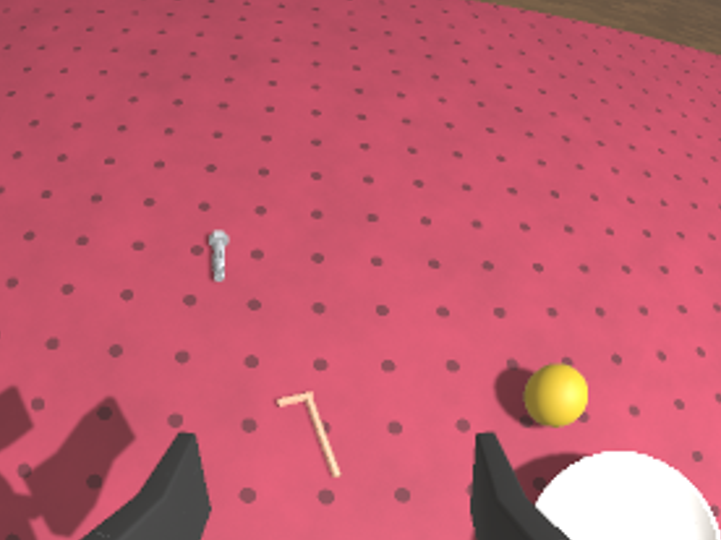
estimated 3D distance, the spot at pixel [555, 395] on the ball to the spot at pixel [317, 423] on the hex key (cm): 15
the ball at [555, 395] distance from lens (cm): 34
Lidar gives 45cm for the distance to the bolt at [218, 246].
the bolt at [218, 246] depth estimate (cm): 45
